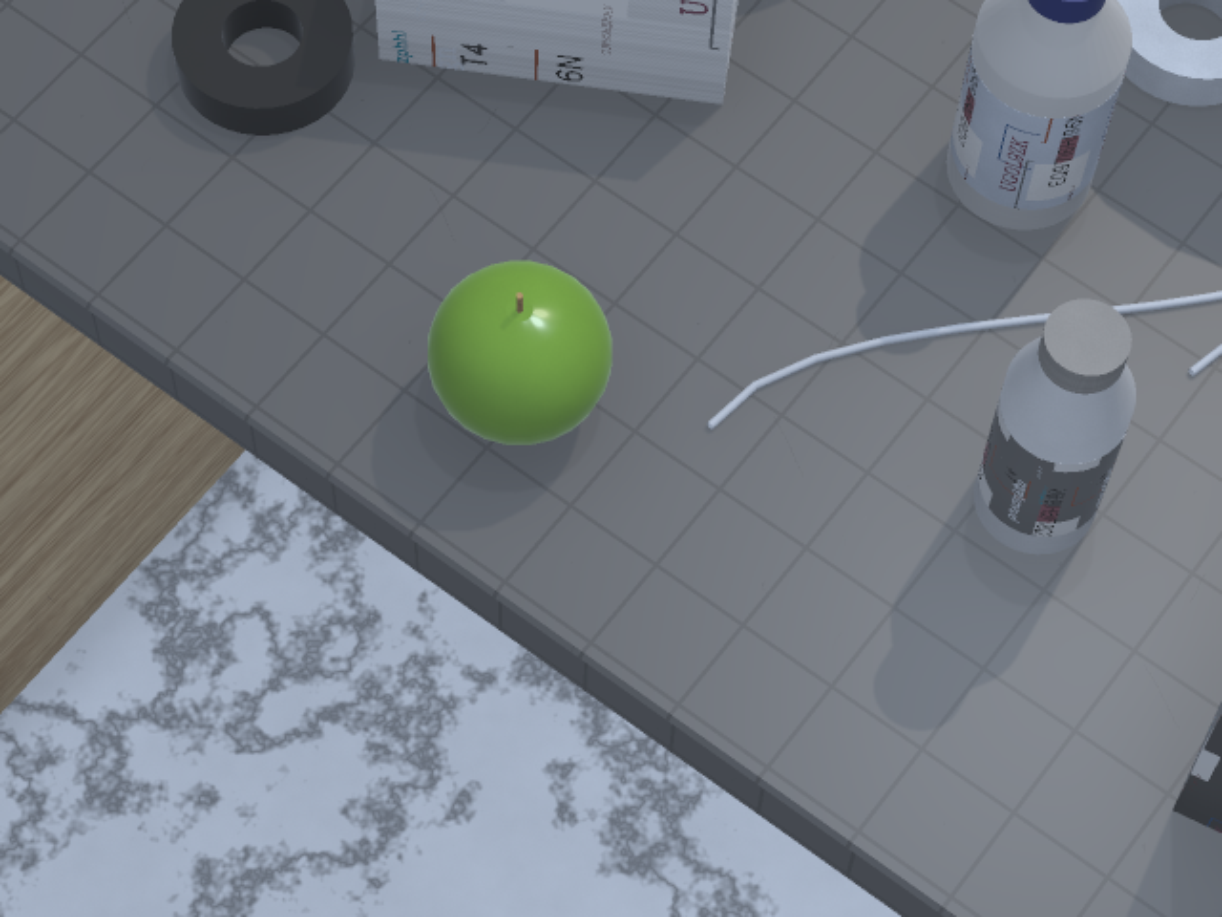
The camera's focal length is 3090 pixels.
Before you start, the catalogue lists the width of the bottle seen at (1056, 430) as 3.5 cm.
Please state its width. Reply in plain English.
3.5 cm
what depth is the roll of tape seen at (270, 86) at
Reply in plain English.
That's 95.6 cm.
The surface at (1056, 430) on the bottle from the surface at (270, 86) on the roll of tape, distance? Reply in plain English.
I get 27.5 cm.
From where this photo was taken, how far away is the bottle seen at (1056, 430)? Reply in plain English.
The camera is 84.2 cm from the bottle seen at (1056, 430).
